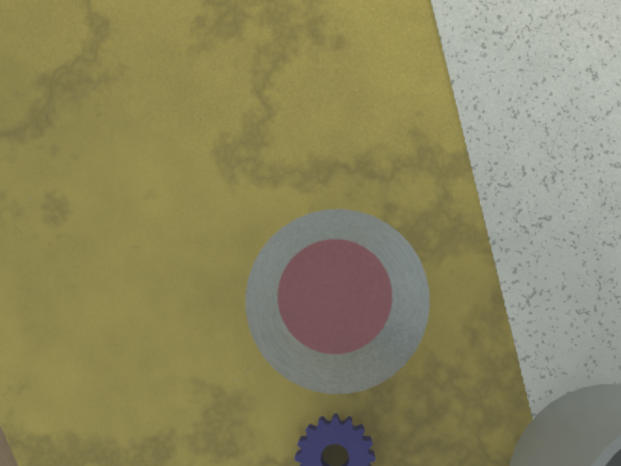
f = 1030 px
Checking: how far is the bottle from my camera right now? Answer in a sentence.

I'd estimate 0.268 m.

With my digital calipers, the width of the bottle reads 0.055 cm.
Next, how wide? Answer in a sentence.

It looks closer to 0.055 m, so I'd double-check that 0.055 cm.

